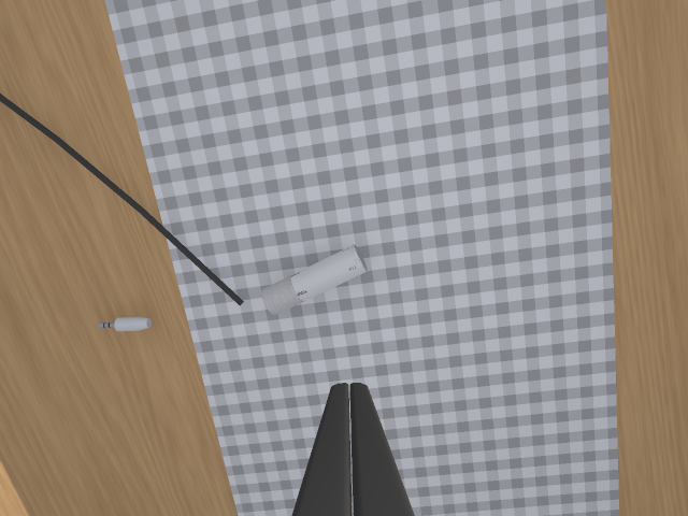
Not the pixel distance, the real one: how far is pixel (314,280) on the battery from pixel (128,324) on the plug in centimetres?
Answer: approximately 13cm
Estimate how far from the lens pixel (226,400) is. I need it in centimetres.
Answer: approximately 30cm
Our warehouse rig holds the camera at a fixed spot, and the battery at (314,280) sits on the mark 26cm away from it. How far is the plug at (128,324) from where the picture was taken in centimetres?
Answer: approximately 29cm
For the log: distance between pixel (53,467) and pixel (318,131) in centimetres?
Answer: approximately 32cm
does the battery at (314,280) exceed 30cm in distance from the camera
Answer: nope
